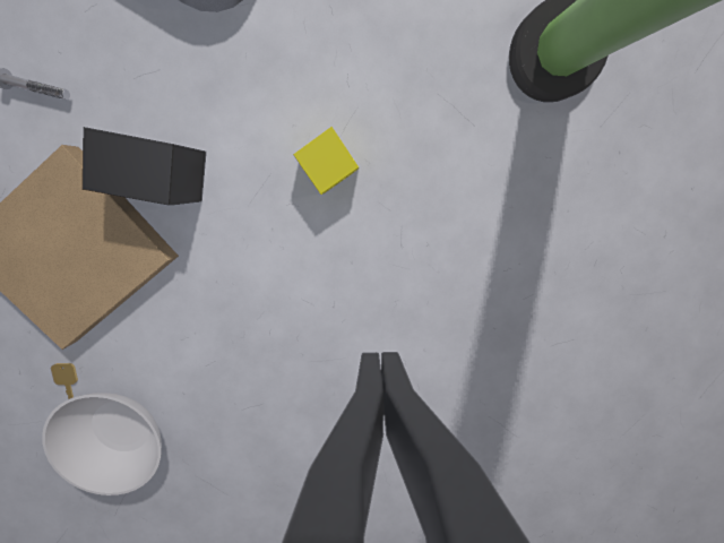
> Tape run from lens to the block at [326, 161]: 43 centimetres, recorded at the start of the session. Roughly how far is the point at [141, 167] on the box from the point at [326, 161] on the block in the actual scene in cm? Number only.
19.4
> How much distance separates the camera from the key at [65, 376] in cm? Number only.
54
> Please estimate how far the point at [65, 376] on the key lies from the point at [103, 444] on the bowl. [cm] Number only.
11.8
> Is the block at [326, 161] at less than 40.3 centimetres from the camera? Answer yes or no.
no
